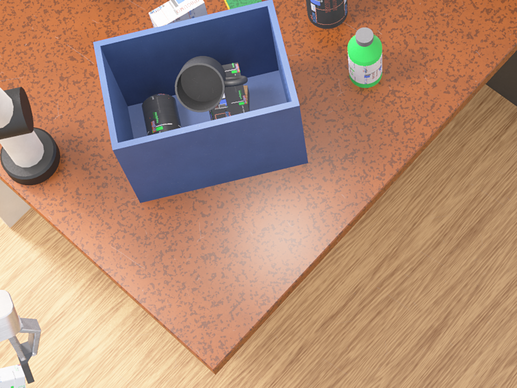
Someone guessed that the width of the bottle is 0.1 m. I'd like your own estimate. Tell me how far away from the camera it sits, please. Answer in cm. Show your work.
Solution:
Real size ≈ 5.8 cm
Edges: (348, 57), (382, 57)
Size in the image = 382 − 348 = 34 px
Focal length ≈ 1140 px
Depth = focal length × real size ÷ size in the image = 1140 × 5.8 ÷ 34 = 194.5 cm
